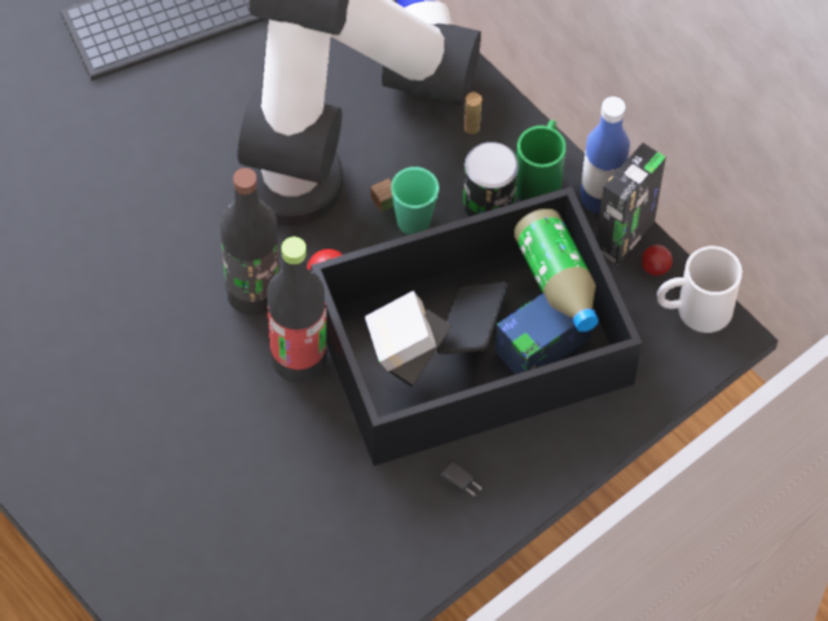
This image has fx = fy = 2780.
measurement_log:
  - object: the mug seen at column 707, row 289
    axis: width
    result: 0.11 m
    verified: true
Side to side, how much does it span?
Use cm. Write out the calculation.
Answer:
Physical size = 11.0 cm (given)
No estimate is needed, so the answer is 11.0 cm.
